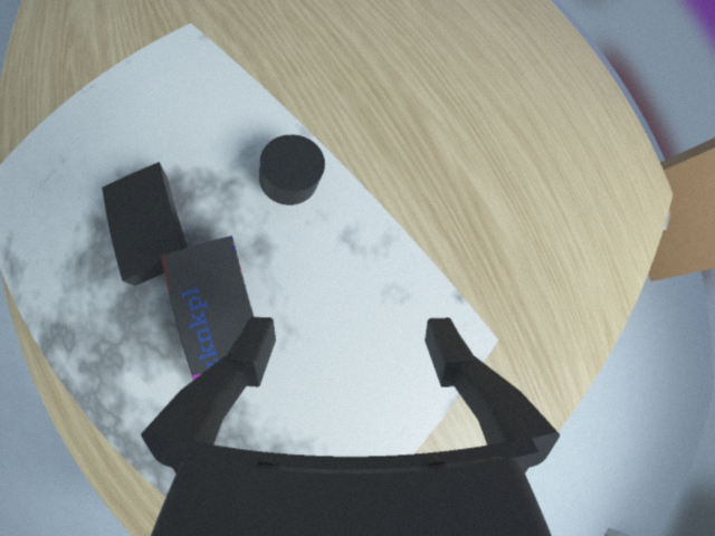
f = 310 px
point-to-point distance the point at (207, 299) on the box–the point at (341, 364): 94mm
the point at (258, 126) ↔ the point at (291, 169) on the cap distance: 58mm
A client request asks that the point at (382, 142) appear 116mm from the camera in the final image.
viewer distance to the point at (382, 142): 233mm
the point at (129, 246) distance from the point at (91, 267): 46mm
